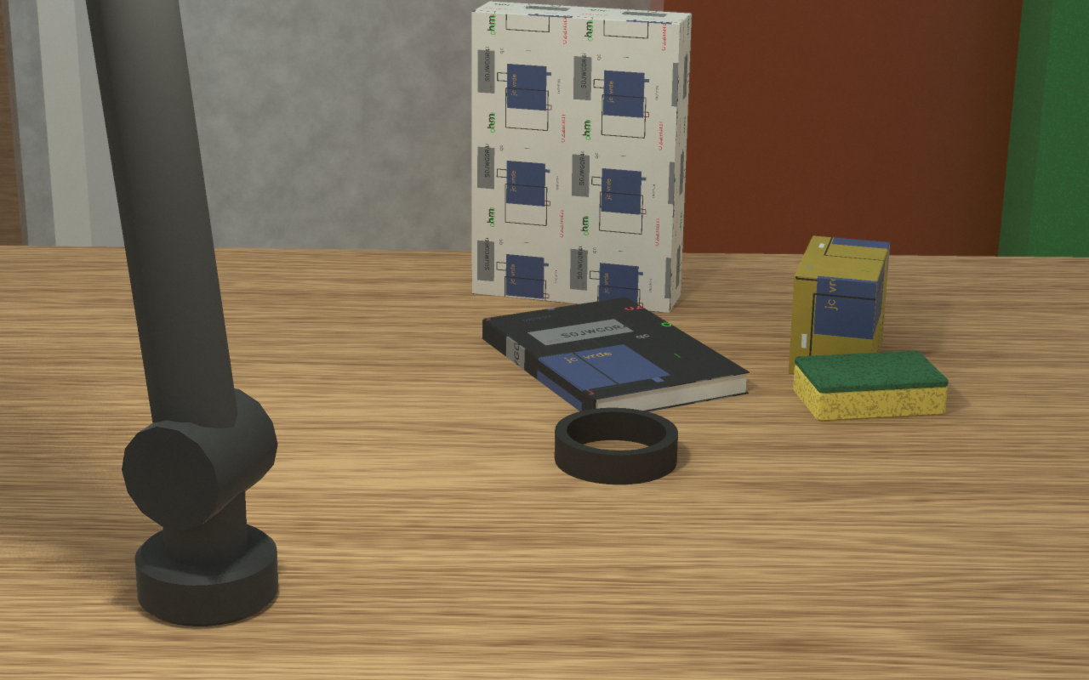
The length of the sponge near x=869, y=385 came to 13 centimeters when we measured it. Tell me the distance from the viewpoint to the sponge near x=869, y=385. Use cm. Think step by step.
True size ≈ 13.0 cm, as given
Edges: (793, 389), (947, 382)
Apparent size = √((947 - 793)² + (389 - 382)²) = 154 px
Focal length ≈ 1910 px
Distance from the camera = focal length · true size / apparent size = 1910 · 13.0 / 154 = 161.2 cm
